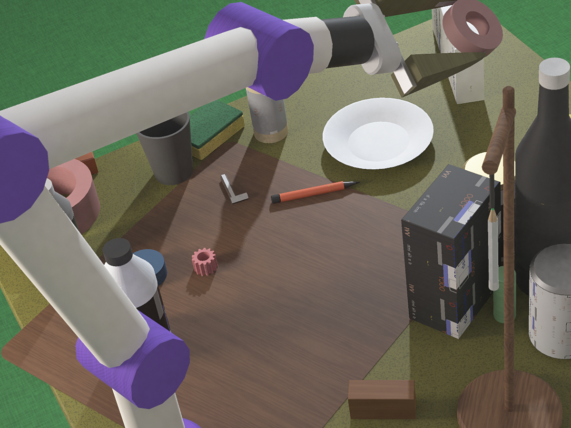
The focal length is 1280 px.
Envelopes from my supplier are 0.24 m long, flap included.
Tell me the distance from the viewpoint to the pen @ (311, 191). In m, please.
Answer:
1.61 m
